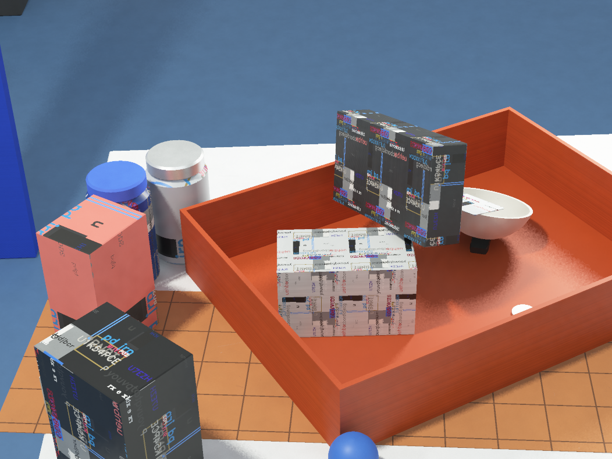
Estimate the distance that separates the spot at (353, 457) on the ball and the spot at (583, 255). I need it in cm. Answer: 39
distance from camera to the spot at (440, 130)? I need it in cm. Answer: 119.4
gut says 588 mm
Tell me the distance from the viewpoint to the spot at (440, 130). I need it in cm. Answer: 119.4
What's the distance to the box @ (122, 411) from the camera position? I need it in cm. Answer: 74.5
